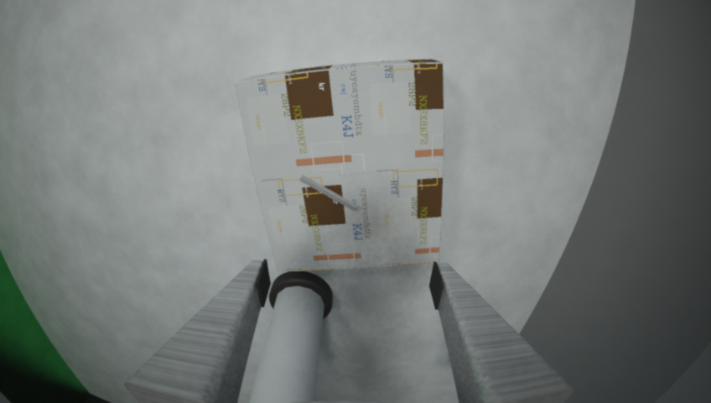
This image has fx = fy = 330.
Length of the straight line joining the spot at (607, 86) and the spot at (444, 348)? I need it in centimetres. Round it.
47 centimetres
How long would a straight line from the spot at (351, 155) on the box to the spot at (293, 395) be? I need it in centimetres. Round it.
24 centimetres
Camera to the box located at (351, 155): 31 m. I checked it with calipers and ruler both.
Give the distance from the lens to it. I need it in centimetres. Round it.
That 31 m doesn't fit this picture. I'd estimate 31 centimetres.
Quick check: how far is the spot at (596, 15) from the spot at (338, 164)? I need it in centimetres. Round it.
35 centimetres
